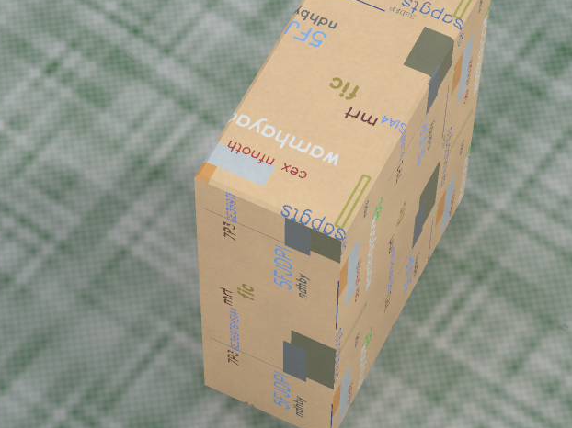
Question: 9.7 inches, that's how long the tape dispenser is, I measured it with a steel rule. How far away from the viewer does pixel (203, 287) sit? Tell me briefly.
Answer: Pixel (203, 287) sits 18.9 inches from the camera.

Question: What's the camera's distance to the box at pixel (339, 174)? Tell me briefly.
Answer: The box at pixel (339, 174) is at a depth of 17.5 inches.

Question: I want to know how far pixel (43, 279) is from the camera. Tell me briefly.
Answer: Pixel (43, 279) has a depth from the camera of 21 inches.

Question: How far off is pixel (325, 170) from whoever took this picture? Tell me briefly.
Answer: Pixel (325, 170) sits 17.5 inches from the camera.

